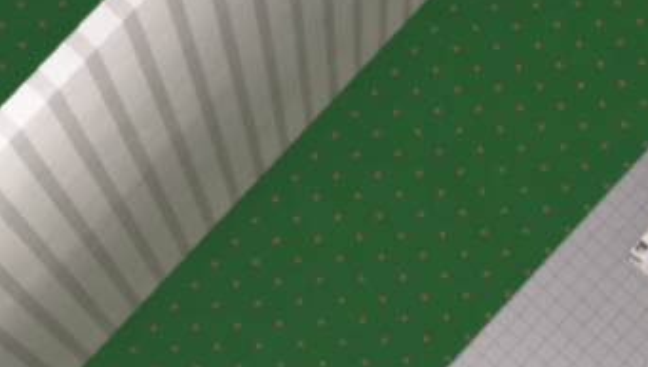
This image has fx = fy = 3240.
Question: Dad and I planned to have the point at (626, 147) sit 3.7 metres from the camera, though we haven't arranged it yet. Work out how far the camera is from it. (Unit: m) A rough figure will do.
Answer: The camera is 3.5 metres from the point at (626, 147).

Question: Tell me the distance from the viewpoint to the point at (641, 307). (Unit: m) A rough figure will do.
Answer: I'd say 2.7 metres.

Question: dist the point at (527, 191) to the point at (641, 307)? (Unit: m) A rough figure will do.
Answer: About 0.9 metres apart.

